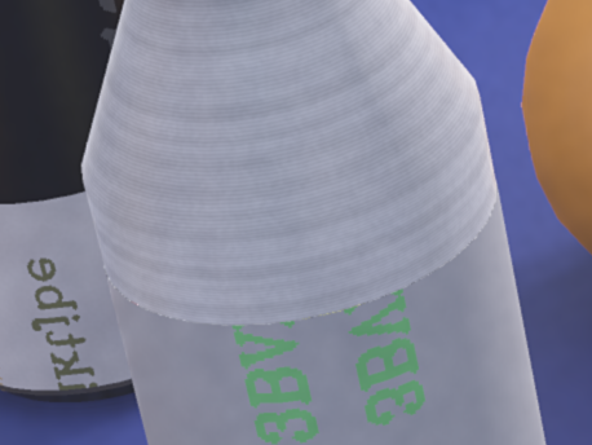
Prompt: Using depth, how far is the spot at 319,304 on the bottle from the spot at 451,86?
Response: roughly 1.3 inches

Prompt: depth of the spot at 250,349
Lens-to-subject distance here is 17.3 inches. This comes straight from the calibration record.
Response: 17.3 inches

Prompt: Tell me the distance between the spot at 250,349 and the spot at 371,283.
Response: roughly 0.7 inches

